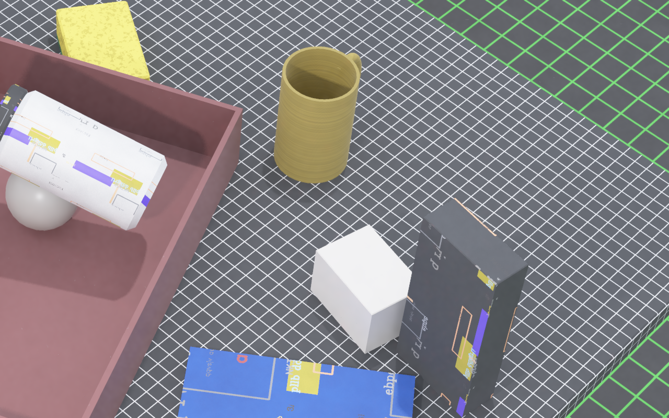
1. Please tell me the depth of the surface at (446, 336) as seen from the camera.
around 5.2 ft
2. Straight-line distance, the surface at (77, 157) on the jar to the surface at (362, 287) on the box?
around 0.9 ft
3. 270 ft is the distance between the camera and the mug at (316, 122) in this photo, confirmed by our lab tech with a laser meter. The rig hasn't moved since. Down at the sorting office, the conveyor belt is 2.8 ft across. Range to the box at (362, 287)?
around 5.3 ft
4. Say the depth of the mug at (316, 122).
270 ft can't be right. It looks like about 5.6 ft.
